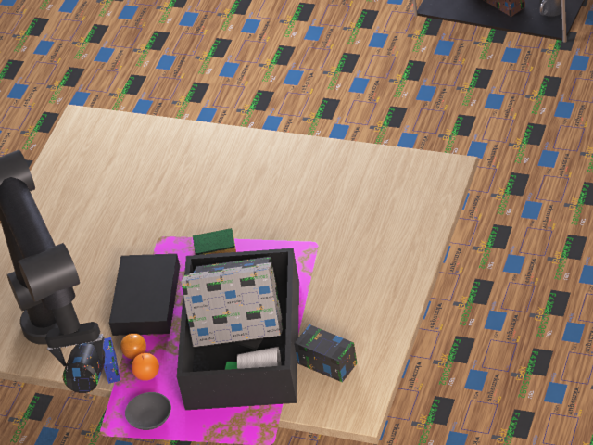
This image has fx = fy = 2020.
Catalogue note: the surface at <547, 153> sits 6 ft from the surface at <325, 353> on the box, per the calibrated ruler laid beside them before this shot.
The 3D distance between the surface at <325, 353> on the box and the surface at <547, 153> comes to 6 ft.
